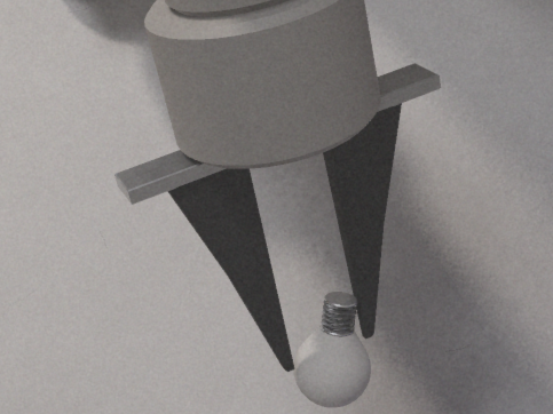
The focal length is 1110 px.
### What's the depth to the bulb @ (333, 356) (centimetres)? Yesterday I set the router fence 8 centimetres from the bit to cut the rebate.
44.8cm.

